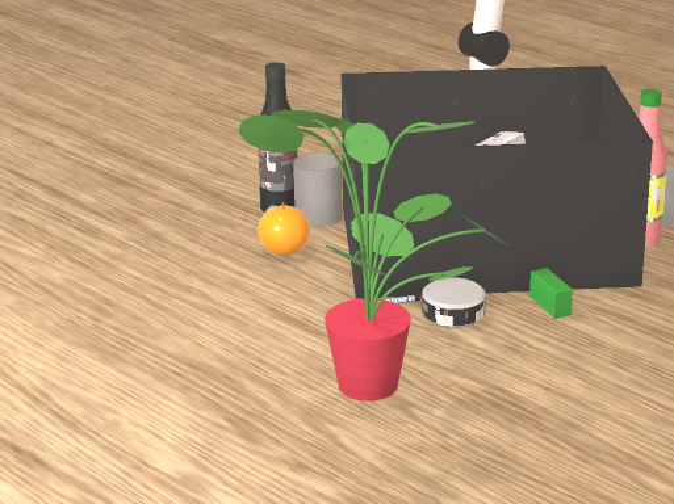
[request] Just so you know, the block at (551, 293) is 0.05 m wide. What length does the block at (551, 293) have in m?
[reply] 0.08 m.
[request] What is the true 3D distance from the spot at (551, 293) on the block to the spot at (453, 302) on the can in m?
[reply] I get 0.15 m.
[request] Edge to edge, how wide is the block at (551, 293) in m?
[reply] 0.05 m
